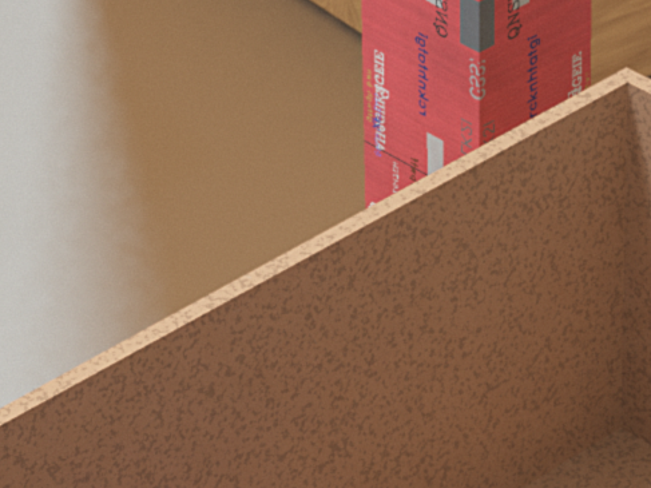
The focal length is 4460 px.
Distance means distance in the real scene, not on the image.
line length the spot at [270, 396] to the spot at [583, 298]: 0.18m
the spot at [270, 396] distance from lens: 1.67m
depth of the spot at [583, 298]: 1.79m
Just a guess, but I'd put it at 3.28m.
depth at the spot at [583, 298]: 1.79m
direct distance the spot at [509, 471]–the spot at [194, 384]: 0.21m
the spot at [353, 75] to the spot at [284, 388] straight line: 1.69m
